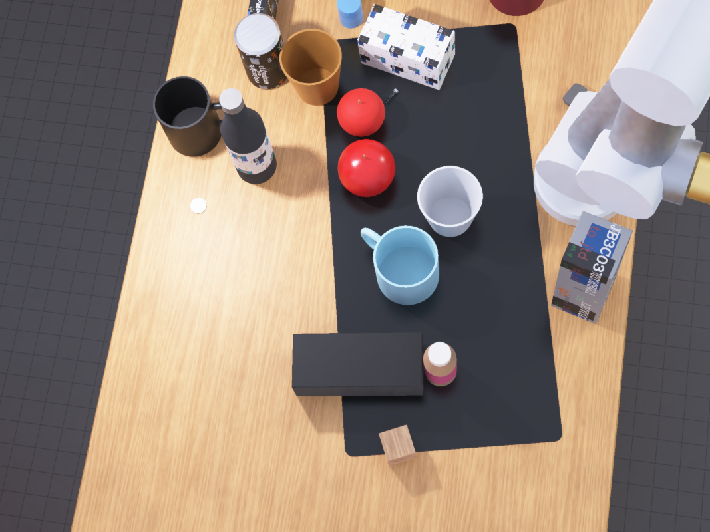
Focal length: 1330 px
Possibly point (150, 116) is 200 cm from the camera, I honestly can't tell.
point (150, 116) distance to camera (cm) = 274
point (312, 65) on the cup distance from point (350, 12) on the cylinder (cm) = 10
